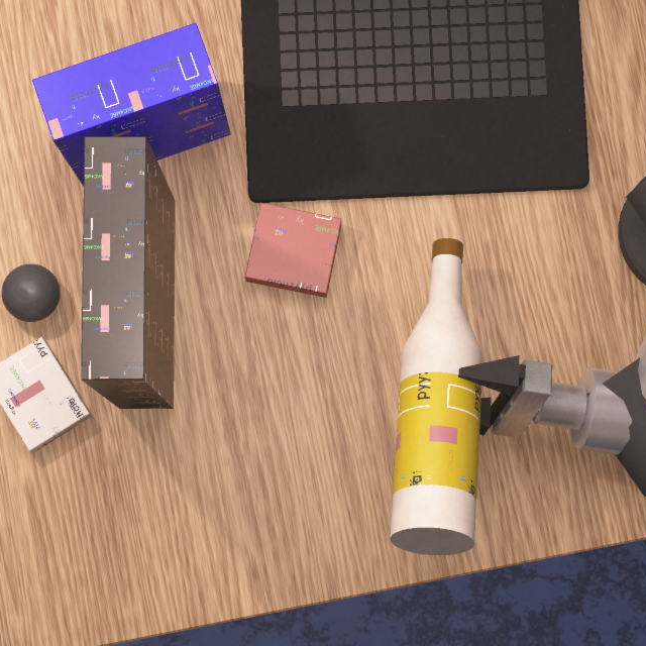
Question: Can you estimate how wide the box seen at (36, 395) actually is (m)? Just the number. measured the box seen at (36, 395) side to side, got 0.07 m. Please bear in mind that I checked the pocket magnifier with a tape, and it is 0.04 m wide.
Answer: 0.07

